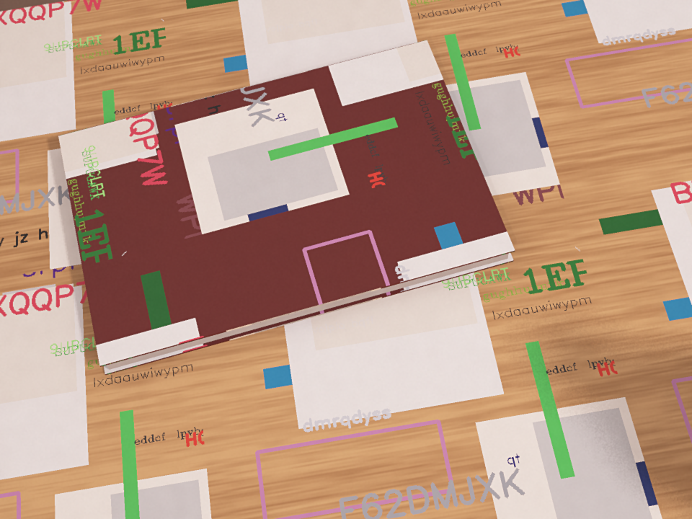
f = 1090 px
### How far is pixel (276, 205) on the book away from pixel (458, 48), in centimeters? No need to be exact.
My estimate is 12 centimeters.

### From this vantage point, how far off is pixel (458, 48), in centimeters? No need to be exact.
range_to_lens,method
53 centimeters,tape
Depth: 53 centimeters.

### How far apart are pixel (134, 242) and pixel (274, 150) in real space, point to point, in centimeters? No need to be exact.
It comes to 8 centimeters.

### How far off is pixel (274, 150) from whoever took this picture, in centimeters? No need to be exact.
The camera is 50 centimeters from pixel (274, 150).

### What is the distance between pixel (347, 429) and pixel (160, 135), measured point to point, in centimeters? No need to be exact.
It comes to 17 centimeters.

